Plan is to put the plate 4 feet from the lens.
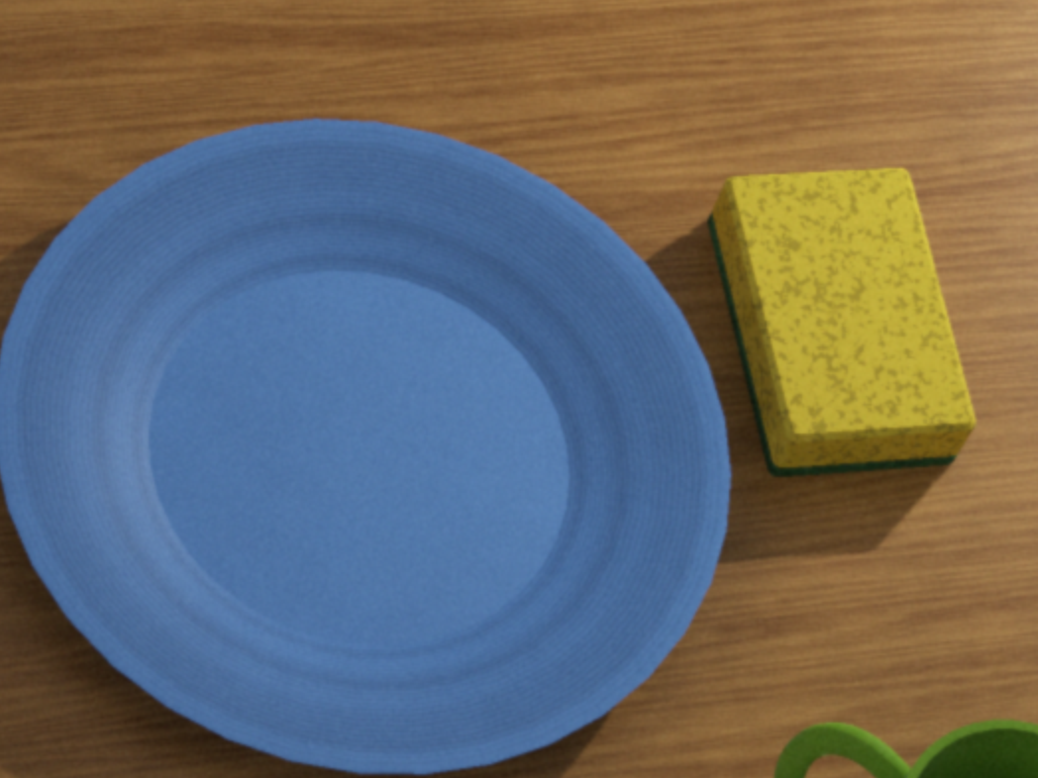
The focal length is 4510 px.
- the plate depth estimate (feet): 5
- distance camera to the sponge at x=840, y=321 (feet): 5
